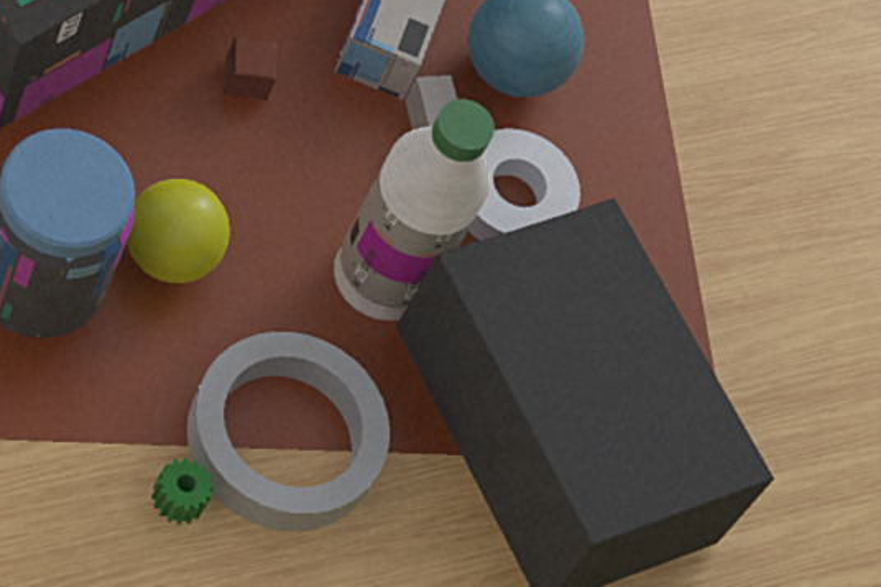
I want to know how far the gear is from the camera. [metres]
Roughly 1.61 m
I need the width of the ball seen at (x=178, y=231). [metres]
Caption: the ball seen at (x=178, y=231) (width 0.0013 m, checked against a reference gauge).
About 0.05 m, going by the photo. Is 0.0013 m a typo?
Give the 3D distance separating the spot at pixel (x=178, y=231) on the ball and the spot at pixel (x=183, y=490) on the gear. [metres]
Roughly 0.14 m
